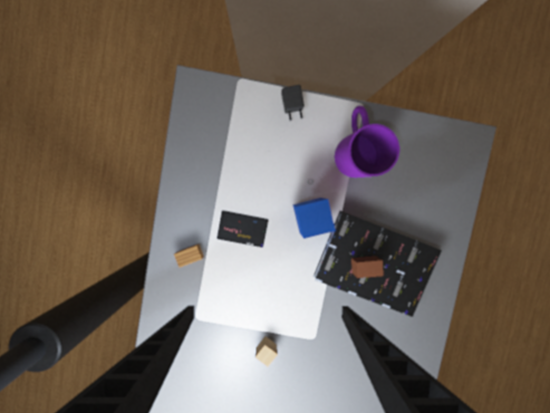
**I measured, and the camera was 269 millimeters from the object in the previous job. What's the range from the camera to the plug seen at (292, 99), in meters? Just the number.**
0.426

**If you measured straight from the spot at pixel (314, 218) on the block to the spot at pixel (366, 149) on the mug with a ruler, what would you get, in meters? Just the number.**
0.16

